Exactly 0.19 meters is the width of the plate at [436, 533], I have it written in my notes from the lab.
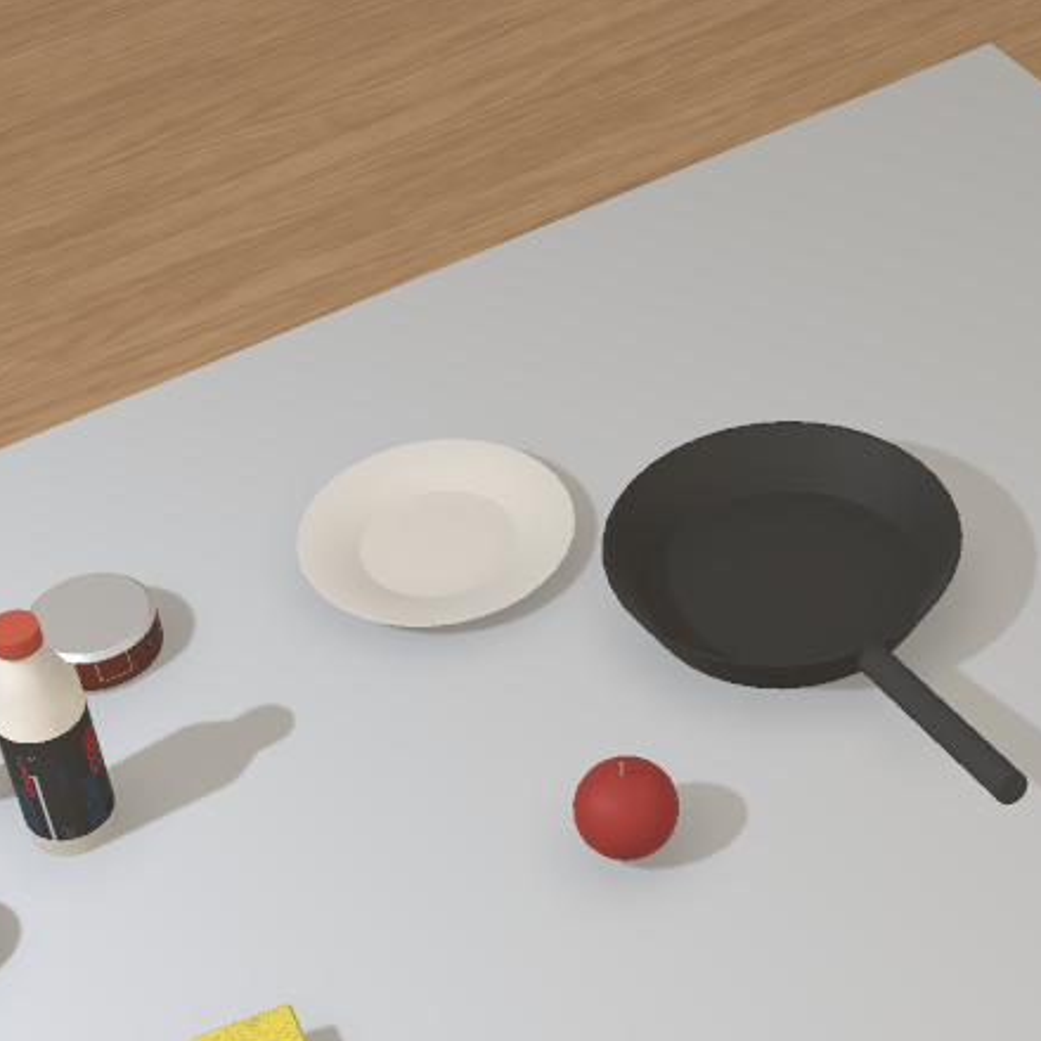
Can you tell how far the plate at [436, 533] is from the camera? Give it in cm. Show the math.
True size = 19.0 cm (given)
Edge pixels: (299, 533), (571, 533)
Size in the image = 571 − 299 = 272 px
Focal length ≈ 2900 px
Depth = focal length × true size ÷ size in the image = 2900 × 19.0 ÷ 272 = 202.6 cm
